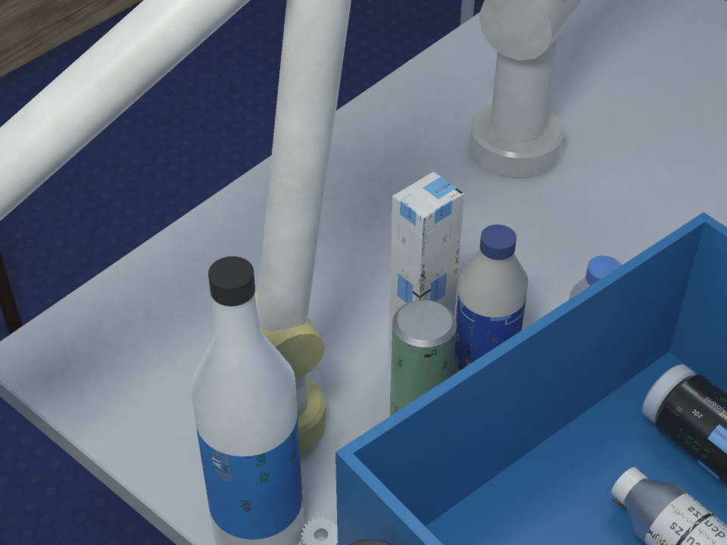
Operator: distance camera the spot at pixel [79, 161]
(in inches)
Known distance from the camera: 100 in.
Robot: 100 in
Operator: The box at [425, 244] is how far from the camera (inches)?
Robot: 37.7 in
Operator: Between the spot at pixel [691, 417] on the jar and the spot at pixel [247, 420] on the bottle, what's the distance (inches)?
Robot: 15.2 in
